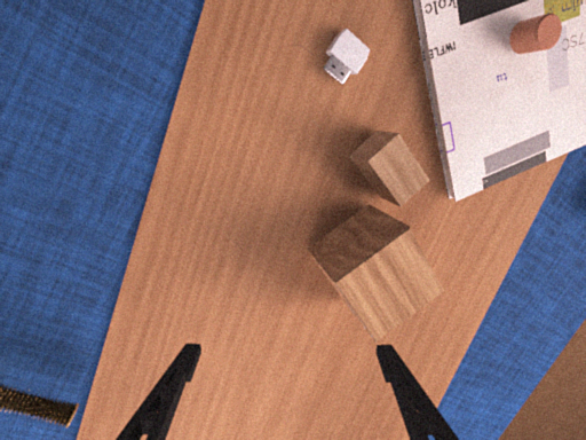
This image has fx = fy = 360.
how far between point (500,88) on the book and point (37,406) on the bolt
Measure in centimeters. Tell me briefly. Roughly 39 cm in a straight line.
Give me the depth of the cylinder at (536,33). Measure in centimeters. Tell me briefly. Close to 23.8 cm.
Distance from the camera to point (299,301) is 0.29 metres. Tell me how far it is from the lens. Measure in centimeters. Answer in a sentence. That's 29 cm.
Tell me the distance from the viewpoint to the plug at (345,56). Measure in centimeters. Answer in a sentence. The depth is 23.6 cm.
